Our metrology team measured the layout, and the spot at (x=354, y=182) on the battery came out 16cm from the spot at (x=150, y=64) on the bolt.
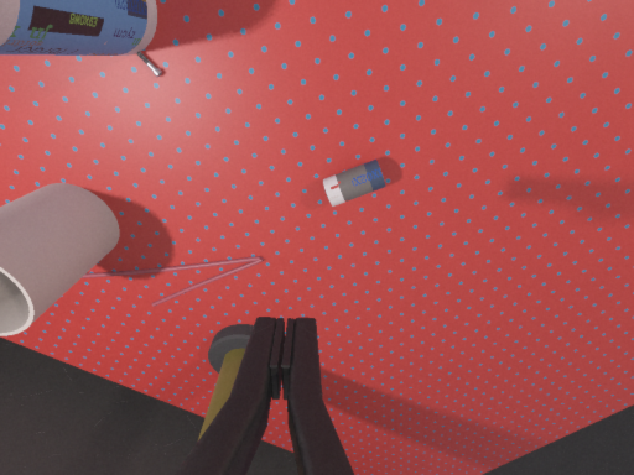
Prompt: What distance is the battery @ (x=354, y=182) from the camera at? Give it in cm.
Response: about 23cm

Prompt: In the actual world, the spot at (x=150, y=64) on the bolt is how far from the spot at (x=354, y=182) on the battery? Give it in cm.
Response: 16cm

